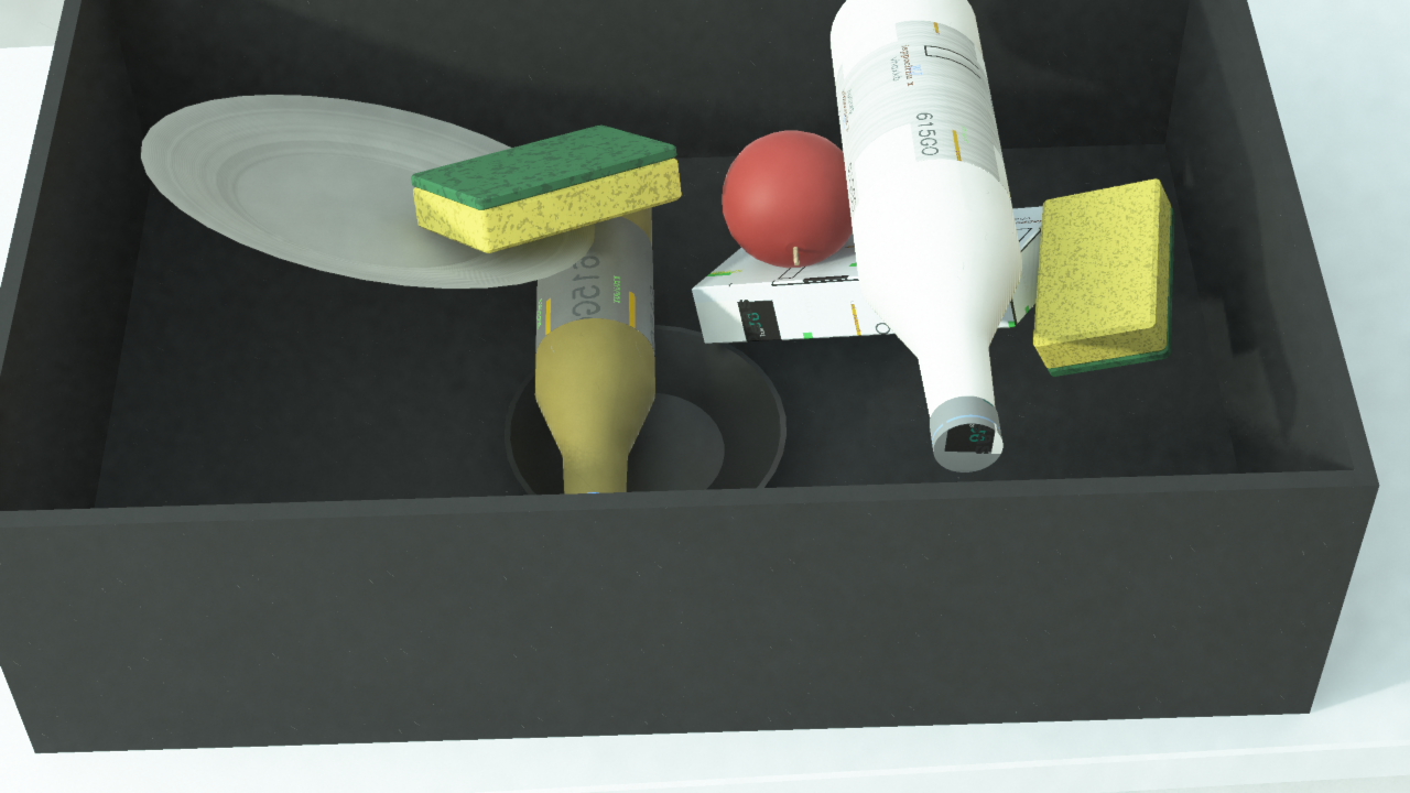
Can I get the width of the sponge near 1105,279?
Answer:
approximately 6.5 cm
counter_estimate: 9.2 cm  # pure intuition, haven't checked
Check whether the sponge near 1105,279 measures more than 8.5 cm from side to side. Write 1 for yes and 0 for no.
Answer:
0
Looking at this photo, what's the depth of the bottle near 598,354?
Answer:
approximately 119.8 cm
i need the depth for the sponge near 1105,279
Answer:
approximately 117.6 cm
